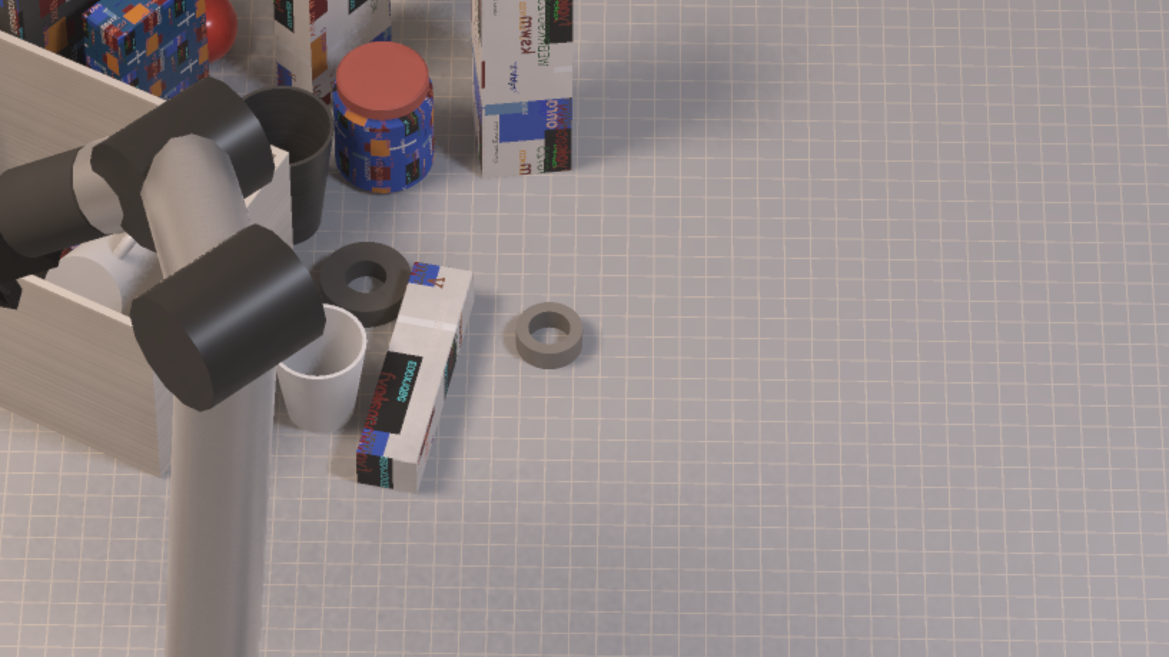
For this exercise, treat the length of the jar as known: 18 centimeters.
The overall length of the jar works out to 18 centimeters.
